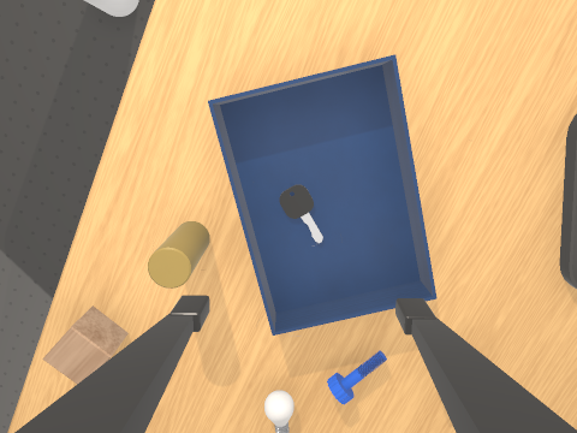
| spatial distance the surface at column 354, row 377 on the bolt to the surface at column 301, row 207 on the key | 5.8 in |
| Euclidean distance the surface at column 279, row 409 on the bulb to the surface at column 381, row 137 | 9.1 in |
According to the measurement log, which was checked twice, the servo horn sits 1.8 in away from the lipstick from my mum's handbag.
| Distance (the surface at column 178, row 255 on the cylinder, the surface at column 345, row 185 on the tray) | 5.3 in |
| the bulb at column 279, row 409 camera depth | 13.6 in |
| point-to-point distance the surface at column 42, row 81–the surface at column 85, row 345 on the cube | 30.9 in |
